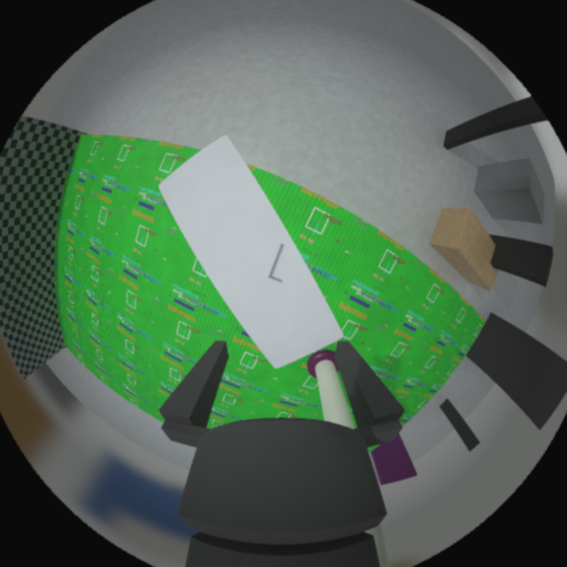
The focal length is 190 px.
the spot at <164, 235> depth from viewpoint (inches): 15.3
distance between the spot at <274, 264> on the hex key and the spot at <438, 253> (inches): 52.6
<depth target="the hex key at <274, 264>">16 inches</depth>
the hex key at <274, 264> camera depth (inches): 16
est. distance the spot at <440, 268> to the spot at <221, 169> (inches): 60
